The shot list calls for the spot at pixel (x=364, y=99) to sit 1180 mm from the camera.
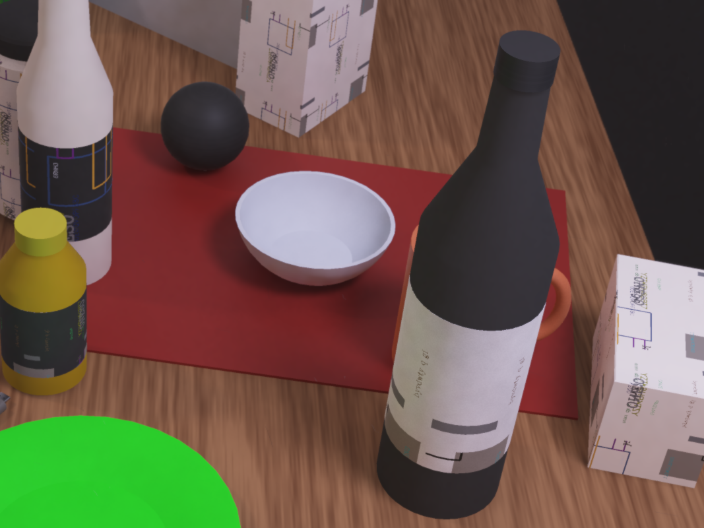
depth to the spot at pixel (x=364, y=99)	1209 mm
